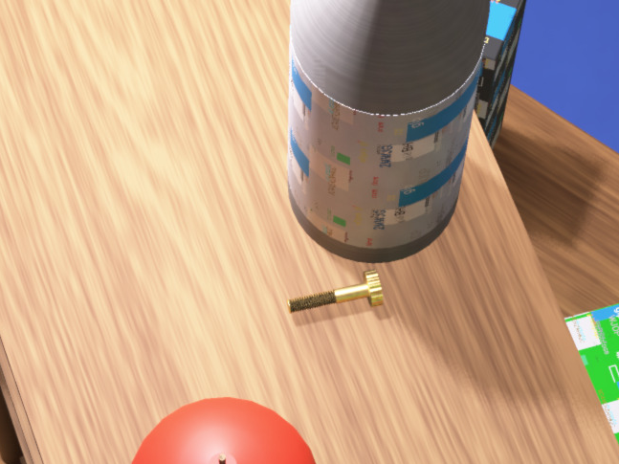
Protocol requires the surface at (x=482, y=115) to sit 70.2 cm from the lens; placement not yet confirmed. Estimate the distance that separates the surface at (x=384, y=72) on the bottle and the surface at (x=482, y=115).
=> About 66.7 cm apart.
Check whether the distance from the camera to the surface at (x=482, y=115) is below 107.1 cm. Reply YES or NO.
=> NO
